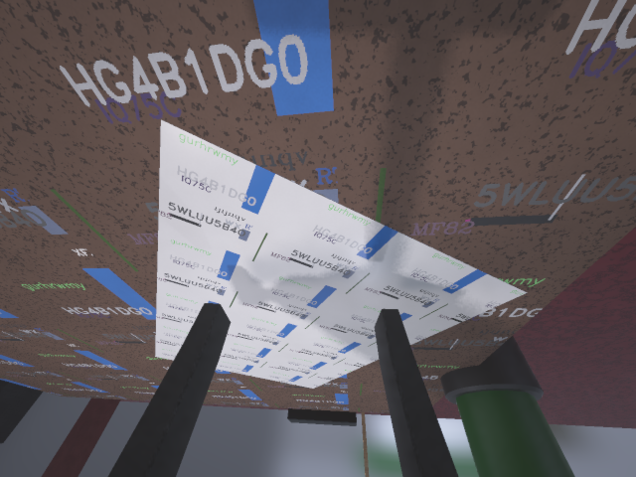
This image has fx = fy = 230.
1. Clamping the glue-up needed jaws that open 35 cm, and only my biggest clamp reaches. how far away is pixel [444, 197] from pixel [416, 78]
4.9 cm
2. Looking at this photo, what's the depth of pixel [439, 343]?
20.2 cm
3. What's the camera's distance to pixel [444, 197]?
9.9 cm
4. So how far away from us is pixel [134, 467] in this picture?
7.6 cm
